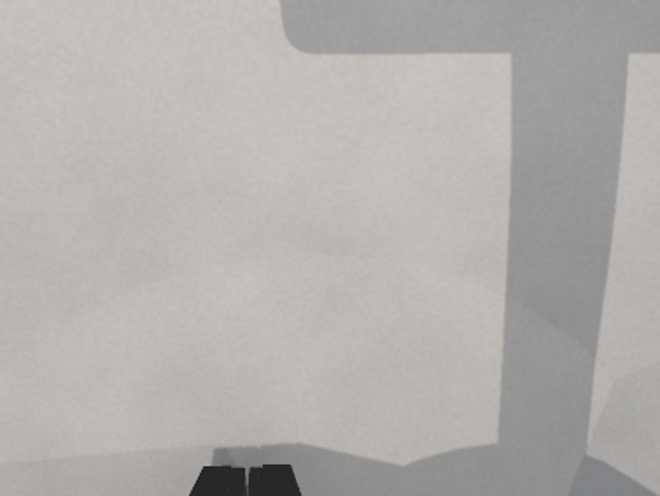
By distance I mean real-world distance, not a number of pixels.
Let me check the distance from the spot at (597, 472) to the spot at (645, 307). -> 34 millimetres
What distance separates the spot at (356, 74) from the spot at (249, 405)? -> 57 millimetres
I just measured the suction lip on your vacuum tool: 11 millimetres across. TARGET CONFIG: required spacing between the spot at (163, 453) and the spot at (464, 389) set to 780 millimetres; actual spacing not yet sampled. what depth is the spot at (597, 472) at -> 125 millimetres
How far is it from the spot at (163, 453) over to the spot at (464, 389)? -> 51 millimetres
